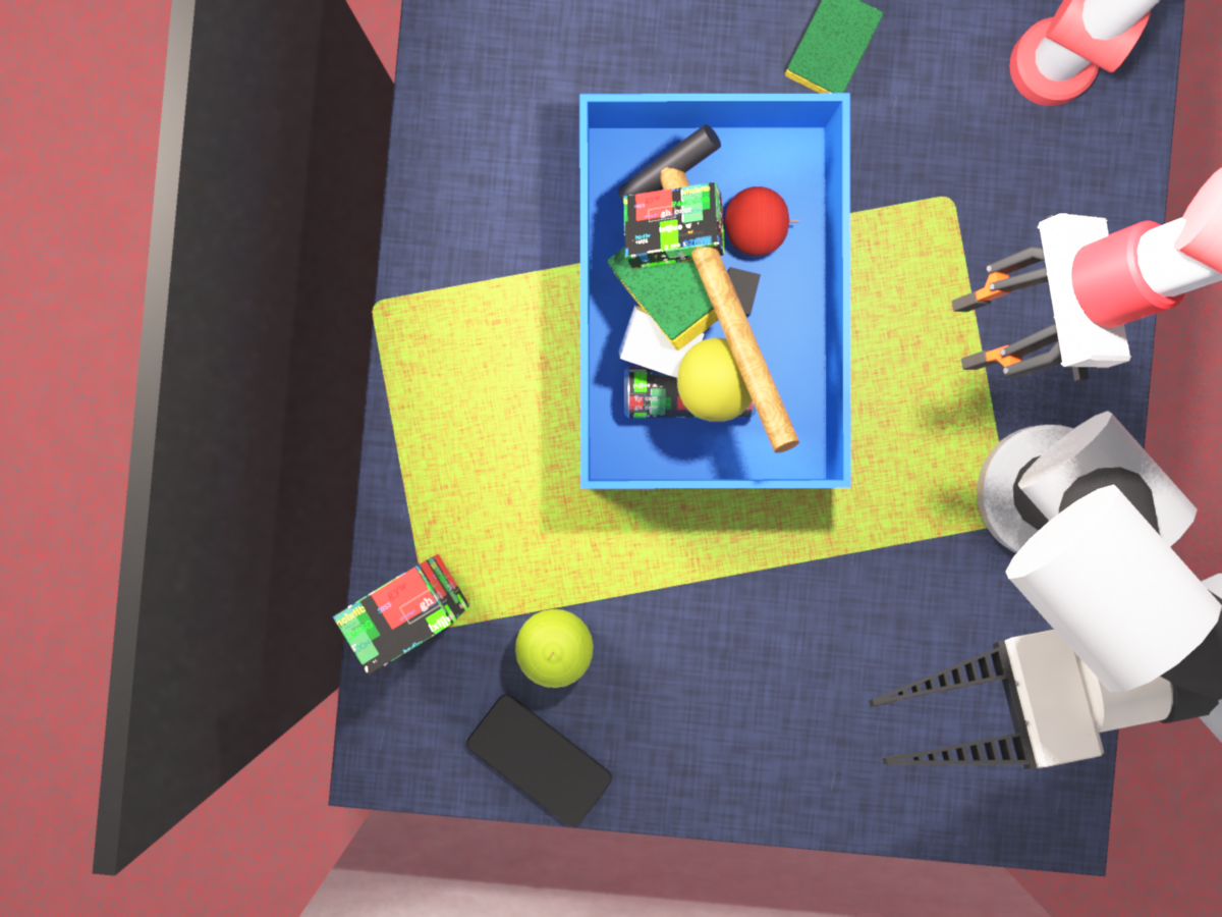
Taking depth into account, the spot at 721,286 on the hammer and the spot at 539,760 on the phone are 53 cm apart.
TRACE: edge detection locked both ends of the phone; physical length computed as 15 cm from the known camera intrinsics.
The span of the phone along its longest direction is 15 cm.
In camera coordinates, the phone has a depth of 159 cm.
